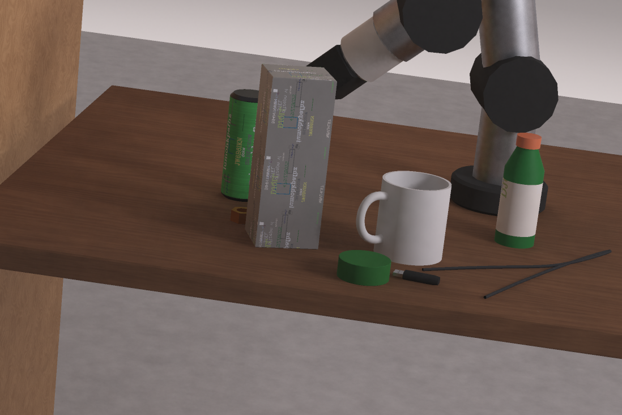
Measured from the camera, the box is 2.2m away.
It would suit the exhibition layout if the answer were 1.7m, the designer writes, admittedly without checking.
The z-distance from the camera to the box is 2.2m.
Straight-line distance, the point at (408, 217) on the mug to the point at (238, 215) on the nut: 0.2m.
